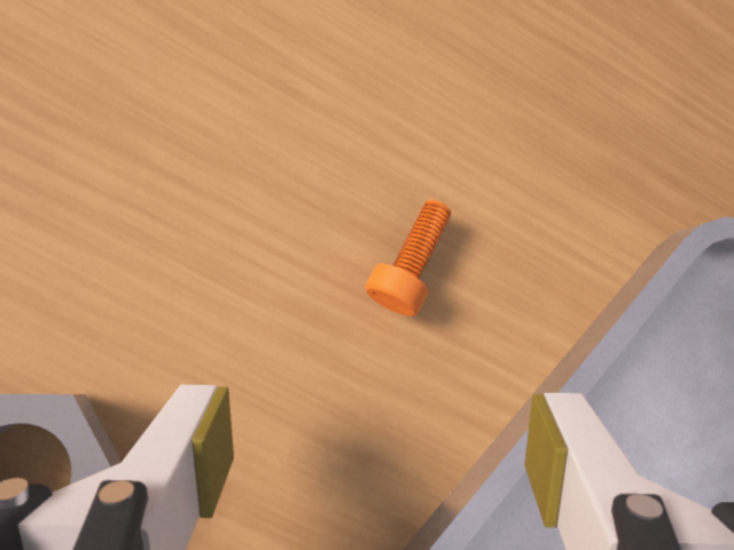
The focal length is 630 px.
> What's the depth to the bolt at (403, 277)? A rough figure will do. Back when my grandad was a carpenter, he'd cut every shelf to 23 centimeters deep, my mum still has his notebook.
15 centimeters
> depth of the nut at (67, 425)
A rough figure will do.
13 centimeters
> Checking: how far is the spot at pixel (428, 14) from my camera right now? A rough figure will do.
19 centimeters
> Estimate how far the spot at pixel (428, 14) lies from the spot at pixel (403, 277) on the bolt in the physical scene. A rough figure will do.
9 centimeters
